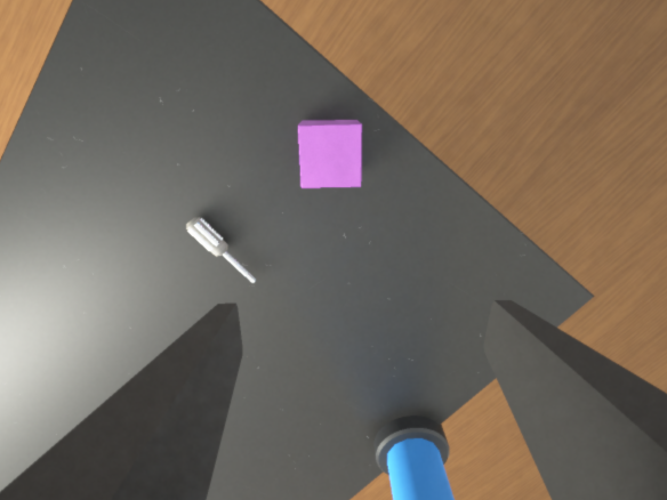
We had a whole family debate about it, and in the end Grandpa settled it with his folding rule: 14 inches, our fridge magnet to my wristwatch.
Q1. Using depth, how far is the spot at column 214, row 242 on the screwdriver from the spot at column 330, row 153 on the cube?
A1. 5.4 inches

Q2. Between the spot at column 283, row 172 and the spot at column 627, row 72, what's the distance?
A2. 38.1 inches

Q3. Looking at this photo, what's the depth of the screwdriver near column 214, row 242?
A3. 12.8 inches

